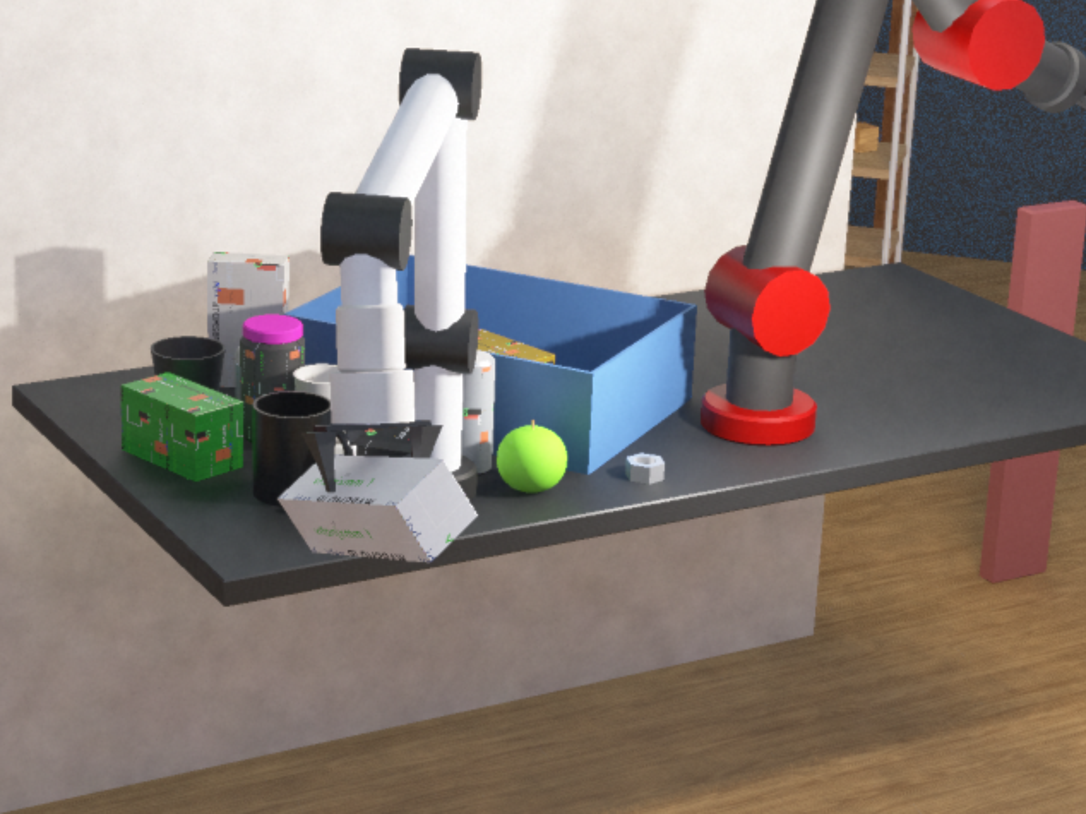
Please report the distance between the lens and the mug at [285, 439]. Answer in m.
Approximately 2.69 m
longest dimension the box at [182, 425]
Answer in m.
Approximately 0.15 m
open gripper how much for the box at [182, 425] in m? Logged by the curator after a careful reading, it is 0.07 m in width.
0.07 m
